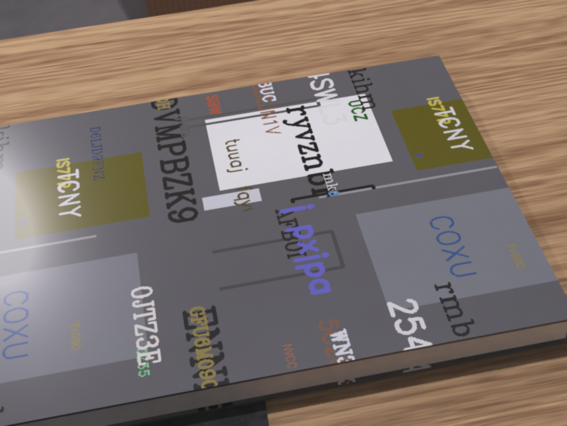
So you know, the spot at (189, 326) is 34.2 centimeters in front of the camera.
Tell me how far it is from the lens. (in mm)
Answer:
342 millimeters
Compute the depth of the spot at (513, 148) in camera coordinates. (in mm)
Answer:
421 millimeters
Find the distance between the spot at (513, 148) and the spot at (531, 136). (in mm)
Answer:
11 millimeters
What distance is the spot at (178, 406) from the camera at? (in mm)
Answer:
330 millimeters
